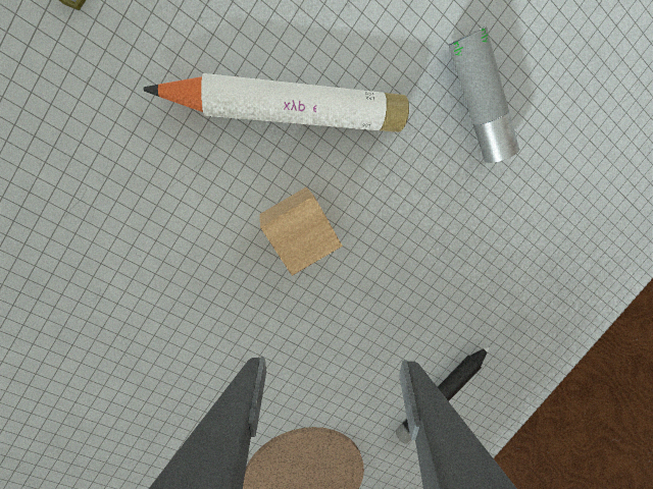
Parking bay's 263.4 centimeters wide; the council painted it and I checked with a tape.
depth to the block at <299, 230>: 17.3 centimeters.
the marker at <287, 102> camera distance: 16.5 centimeters.
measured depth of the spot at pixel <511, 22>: 19 centimeters.
